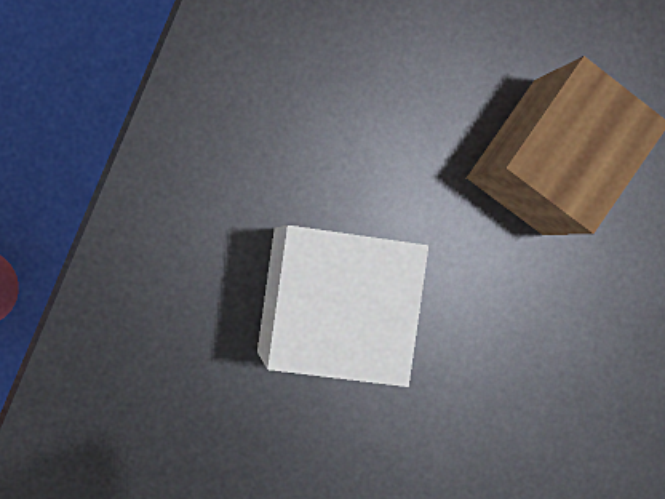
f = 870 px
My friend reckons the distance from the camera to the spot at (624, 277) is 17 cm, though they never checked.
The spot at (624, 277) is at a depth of 26.5 cm.
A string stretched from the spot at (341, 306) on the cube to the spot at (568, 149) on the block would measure 7.2 cm.
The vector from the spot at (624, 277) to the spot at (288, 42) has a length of 12.2 cm.
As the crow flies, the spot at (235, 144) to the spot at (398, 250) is 6.1 cm.
